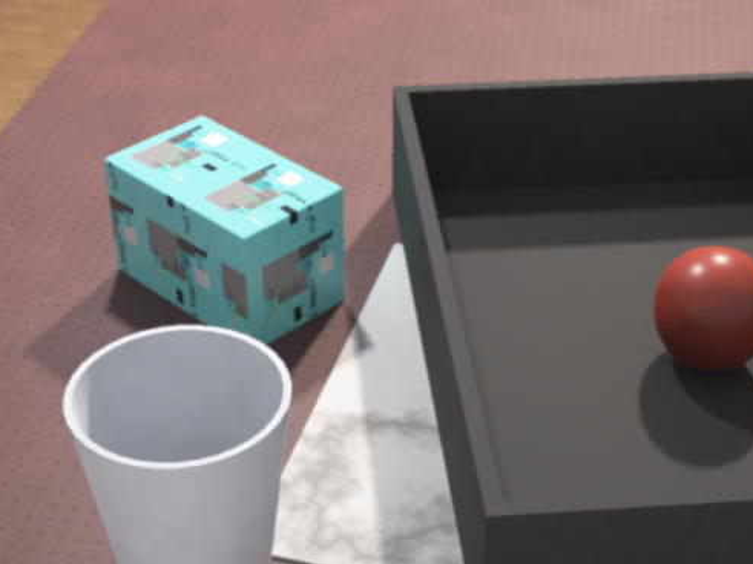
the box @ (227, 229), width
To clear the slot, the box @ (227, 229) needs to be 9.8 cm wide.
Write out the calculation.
Depth ≈ 78.6 cm
Edge pixels: (183, 309), (265, 149)
Span in pixels = √((265 - 183)² + (309 - 149)²) = 180 px
Focal length ≈ 1390 px
Actual span = depth × span in pixels / focal length = 78.6 × 180 / 1390 = 10.2 cm
